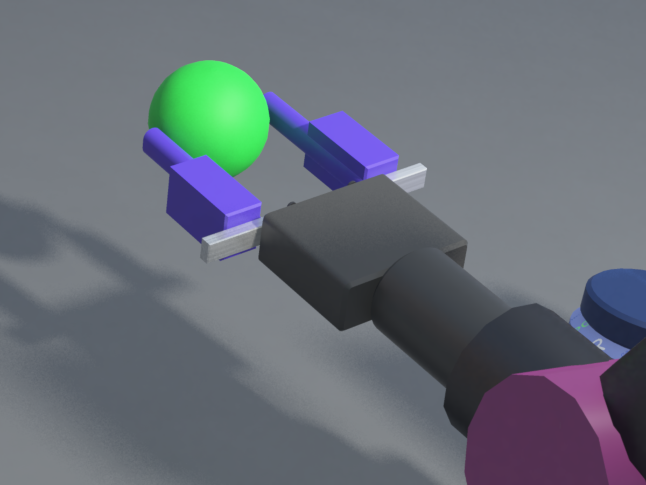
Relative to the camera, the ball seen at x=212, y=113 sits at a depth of 112cm.
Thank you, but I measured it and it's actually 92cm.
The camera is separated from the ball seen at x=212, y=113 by 92cm.
